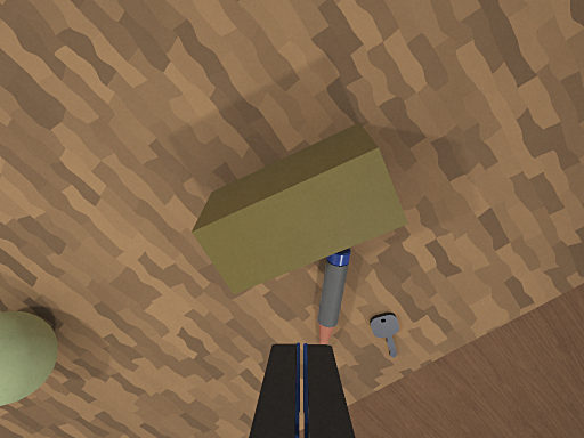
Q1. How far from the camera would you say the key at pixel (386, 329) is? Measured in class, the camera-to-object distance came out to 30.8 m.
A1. That 30.8 m doesn't fit this picture. I'd estimate 30.8 cm.

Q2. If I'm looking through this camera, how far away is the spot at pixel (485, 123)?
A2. ~23.9 cm

